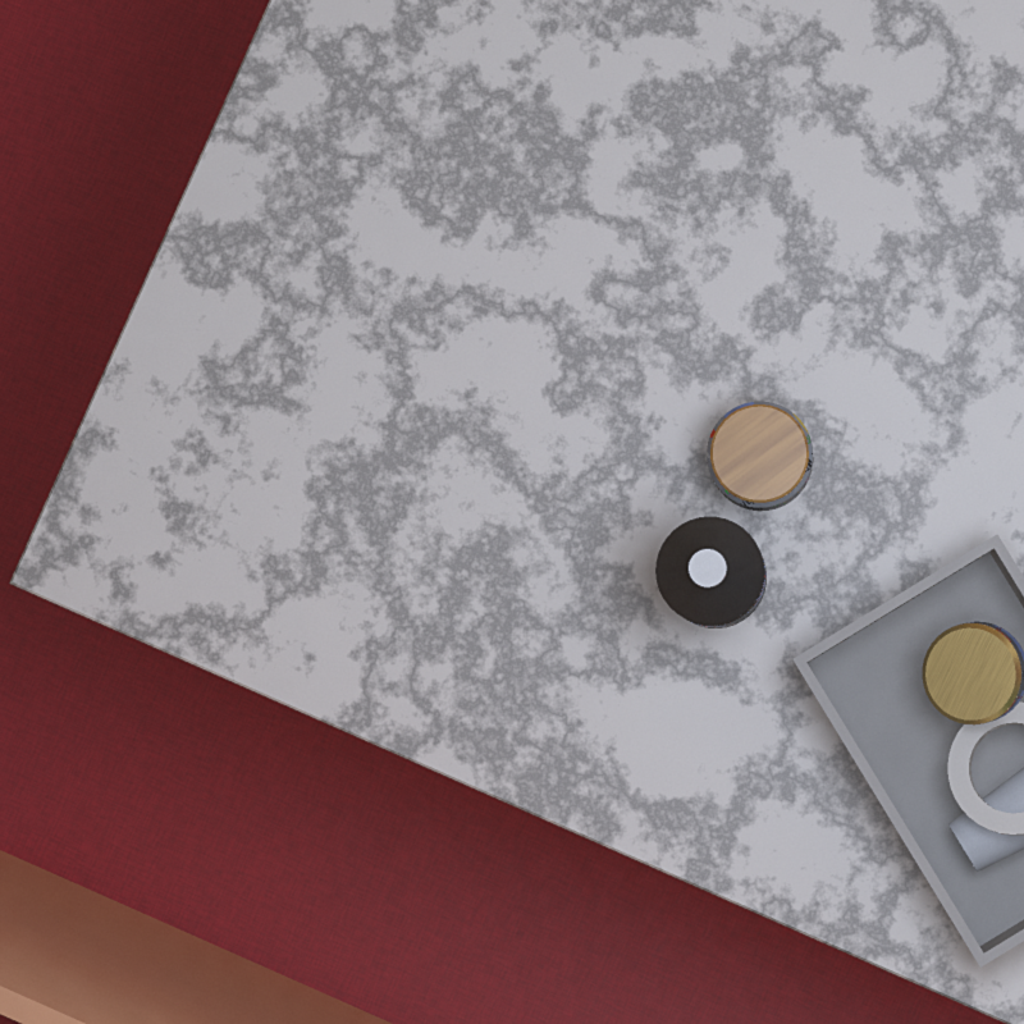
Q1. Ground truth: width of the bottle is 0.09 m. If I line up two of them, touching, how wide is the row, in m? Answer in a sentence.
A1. Going by the figure you gave, it's 0.18 m.

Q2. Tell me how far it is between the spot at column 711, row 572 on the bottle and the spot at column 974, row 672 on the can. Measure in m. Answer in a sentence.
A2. The 3D distance between the spot at column 711, row 572 on the bottle and the spot at column 974, row 672 on the can comes to 0.29 m.

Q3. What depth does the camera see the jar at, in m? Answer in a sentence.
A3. Along the camera's viewing axis, the jar is 4.18 m out.

